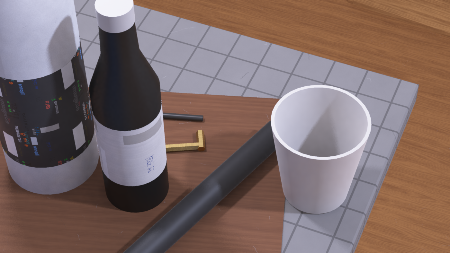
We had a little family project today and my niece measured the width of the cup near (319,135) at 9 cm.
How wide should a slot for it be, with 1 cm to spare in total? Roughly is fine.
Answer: 10 cm.
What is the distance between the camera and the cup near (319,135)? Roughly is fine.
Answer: About 105 cm.
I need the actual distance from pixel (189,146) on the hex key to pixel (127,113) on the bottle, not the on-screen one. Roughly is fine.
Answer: About 17 cm.
